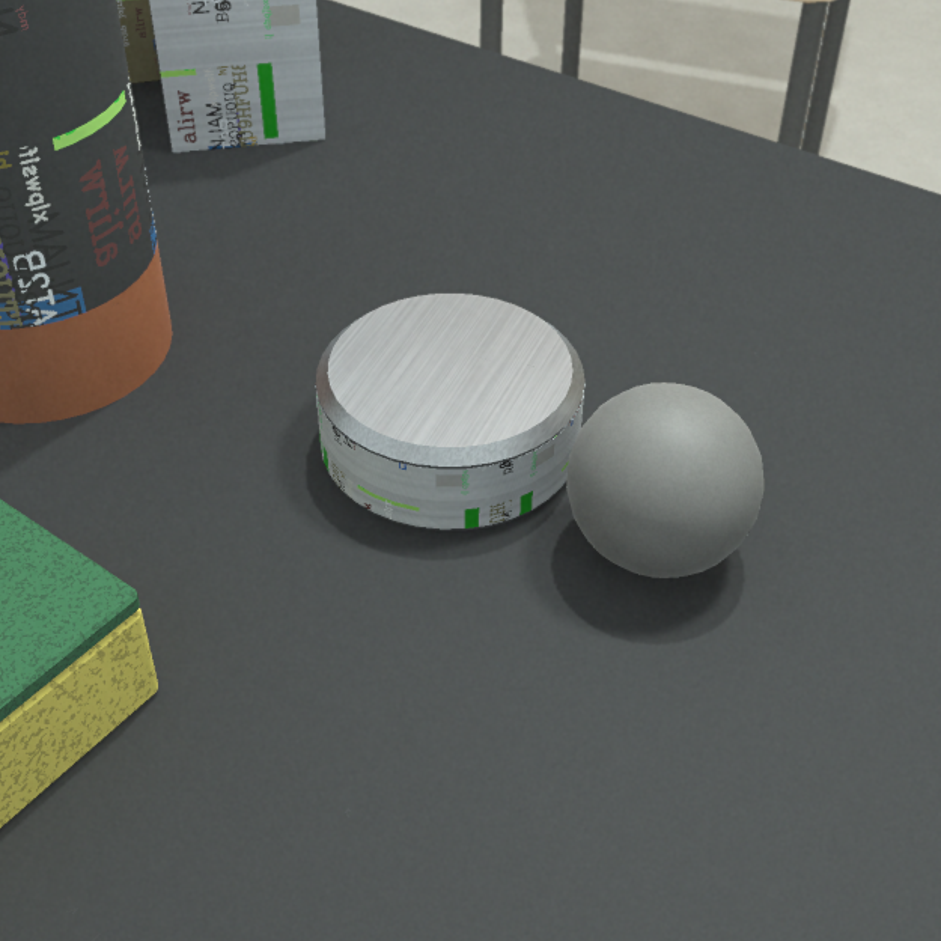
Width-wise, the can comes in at 8 centimeters.
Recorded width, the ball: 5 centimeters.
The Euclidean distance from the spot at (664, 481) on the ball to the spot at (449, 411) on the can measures 7 centimeters.
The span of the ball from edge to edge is 5 centimeters.
